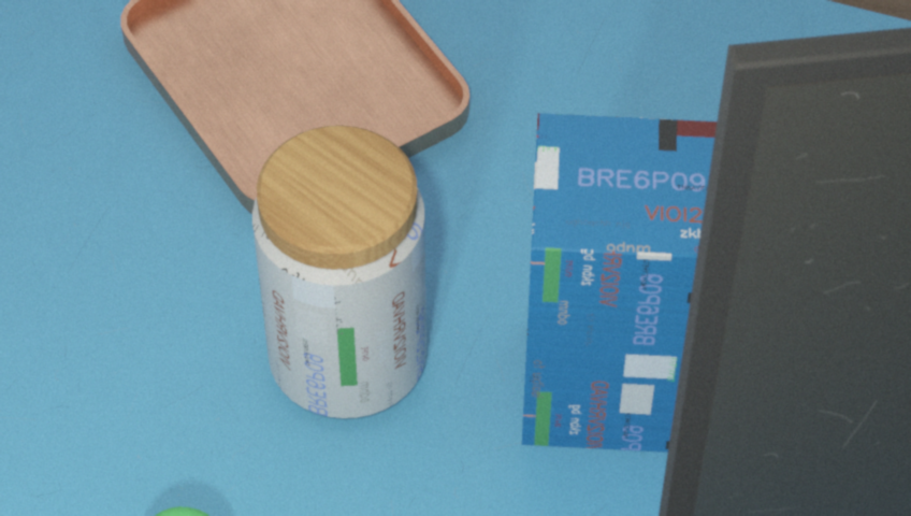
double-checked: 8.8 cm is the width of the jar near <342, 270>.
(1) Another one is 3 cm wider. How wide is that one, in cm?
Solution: 11.8 cm.
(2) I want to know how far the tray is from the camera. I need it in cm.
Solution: 145.7 cm.
